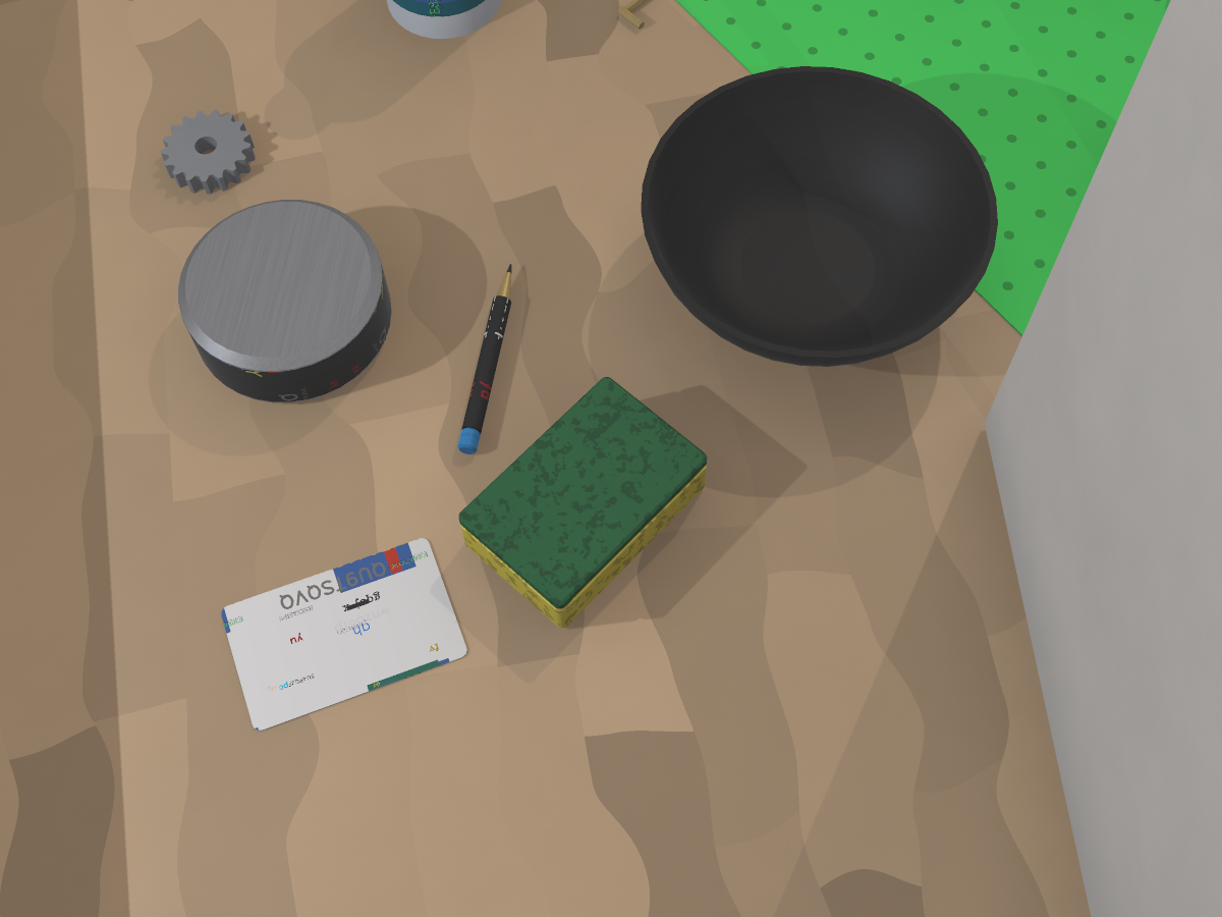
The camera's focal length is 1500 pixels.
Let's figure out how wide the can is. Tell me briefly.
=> The width across the can works out to 0.08 m.
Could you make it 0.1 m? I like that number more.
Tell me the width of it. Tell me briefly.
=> The width across the can works out to 0.08 m.
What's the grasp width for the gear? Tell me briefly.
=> Edge to edge, the gear spans 0.04 m.
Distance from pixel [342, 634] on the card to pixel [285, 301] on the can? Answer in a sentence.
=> In the real scene, pixel [285, 301] on the can and pixel [342, 634] on the card are separated by 0.14 m, point to point.
